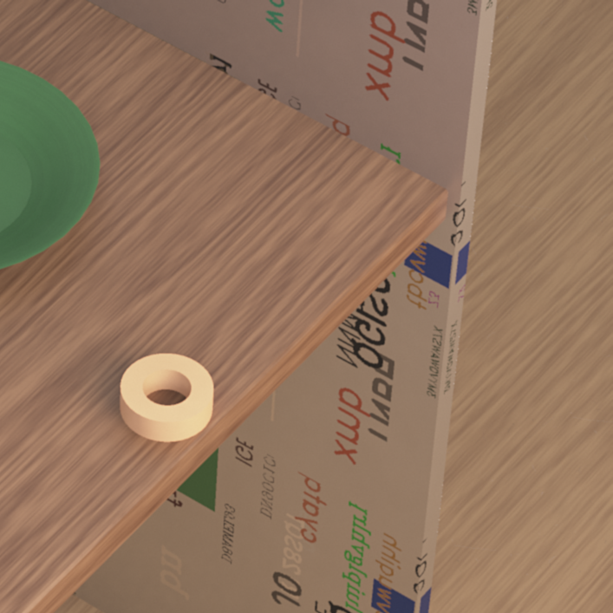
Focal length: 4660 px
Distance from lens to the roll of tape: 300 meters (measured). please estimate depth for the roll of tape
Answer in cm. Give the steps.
300 meters can't be right, so I'll go by the picture.
Actual size ≈ 6.0 cm
Opposite edges: (120, 397), (212, 397)
Size in the image = 212 - 120 = 92 px
Depth = focal length · actual size / size in the image = 4660 · 6.0 / 92 = 303.9 cm
